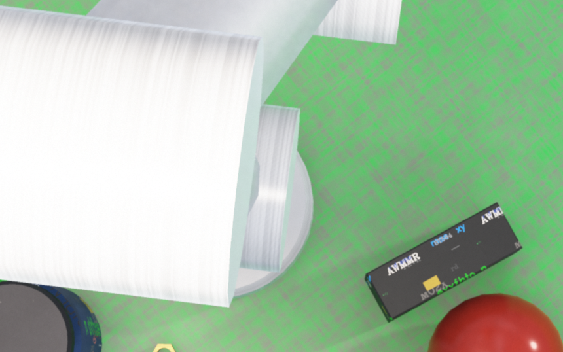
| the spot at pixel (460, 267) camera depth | 43.1 in. |
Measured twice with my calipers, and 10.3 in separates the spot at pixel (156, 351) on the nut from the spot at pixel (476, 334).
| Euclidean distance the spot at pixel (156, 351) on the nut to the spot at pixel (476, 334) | 10.3 in. |
